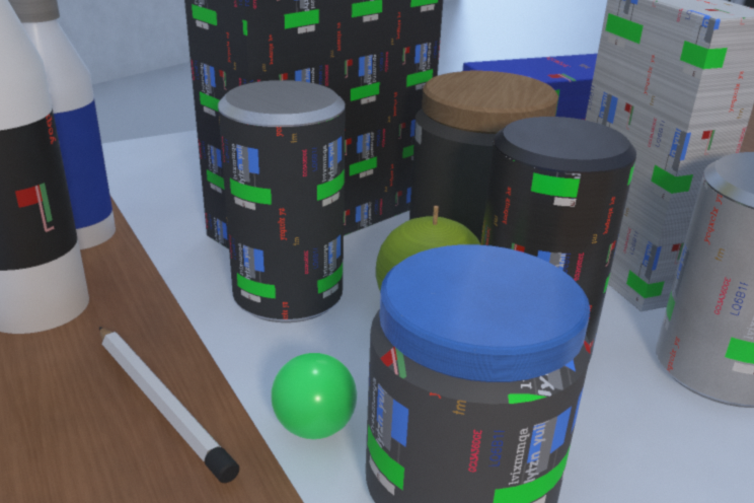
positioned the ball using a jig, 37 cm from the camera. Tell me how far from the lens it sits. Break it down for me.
Distance ≈ 37.0 cm, as given
Answer: 37.0 cm
